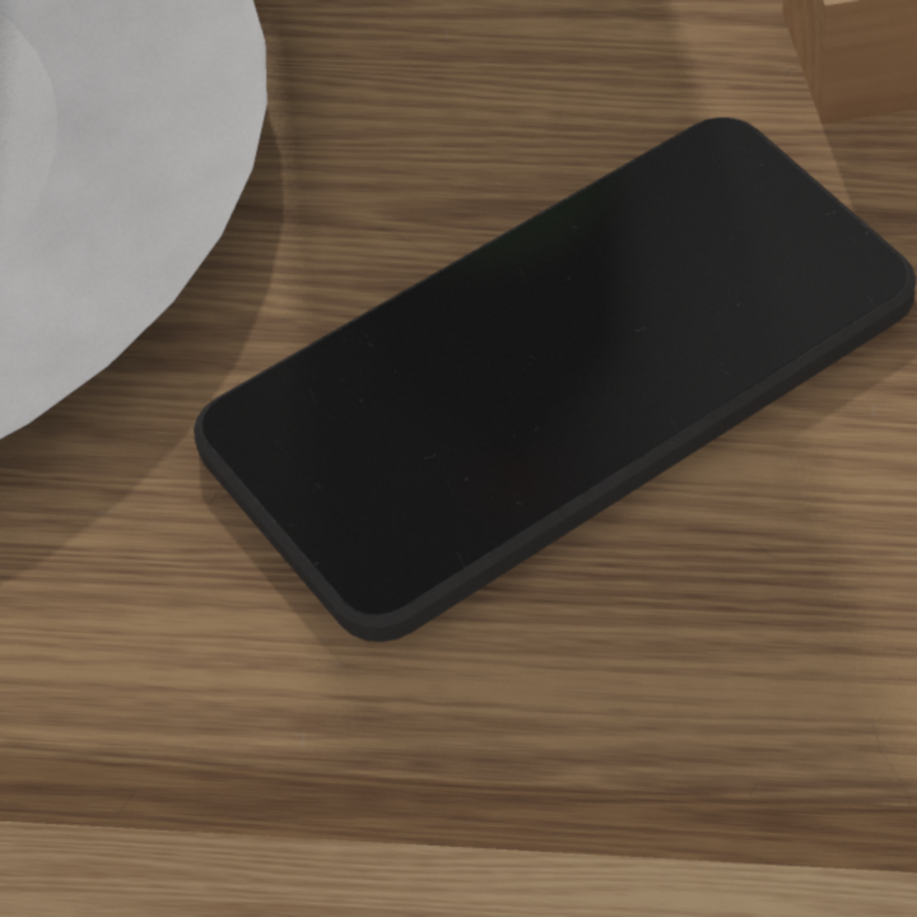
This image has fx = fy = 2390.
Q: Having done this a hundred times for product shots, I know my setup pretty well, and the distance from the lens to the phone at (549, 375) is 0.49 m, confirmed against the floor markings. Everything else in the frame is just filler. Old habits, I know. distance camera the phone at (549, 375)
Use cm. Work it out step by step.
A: Depth ≈ 49.0 cm (your figure)
So the depth is 49.0 cm.
